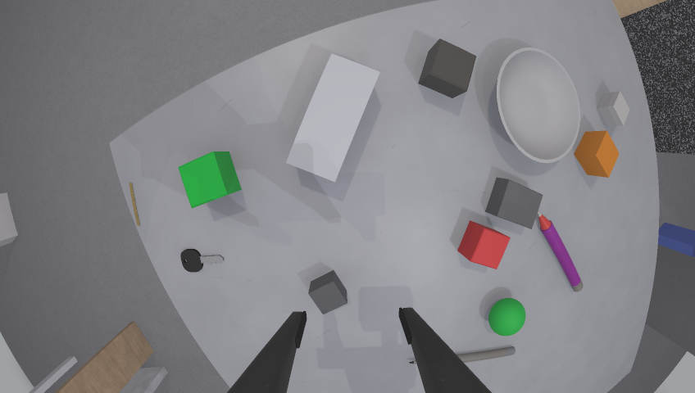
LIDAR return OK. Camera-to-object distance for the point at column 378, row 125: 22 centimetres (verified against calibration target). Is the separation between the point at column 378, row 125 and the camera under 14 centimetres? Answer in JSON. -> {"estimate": false}
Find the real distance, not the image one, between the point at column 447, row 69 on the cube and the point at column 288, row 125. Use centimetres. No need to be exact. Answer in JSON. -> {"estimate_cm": 13}
